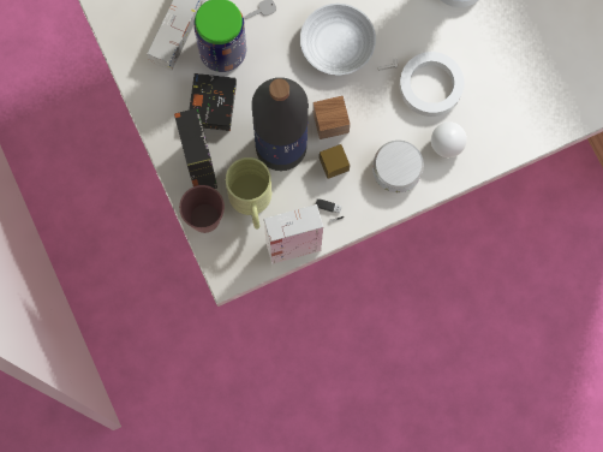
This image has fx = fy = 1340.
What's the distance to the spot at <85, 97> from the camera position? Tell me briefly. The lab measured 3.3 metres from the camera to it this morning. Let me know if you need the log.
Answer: Based on your figure, 3.3 metres.
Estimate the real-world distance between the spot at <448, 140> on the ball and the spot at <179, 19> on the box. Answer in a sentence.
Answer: It comes to 0.51 metres.
